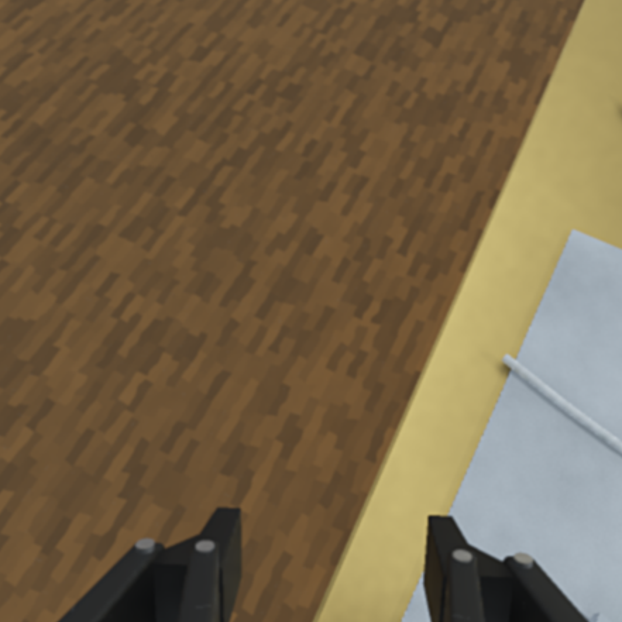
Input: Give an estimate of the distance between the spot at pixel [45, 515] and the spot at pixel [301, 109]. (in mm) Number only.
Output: 1121
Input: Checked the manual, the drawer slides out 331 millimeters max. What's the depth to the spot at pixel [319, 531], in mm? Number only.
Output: 1041
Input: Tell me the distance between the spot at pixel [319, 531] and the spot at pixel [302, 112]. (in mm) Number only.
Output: 1052
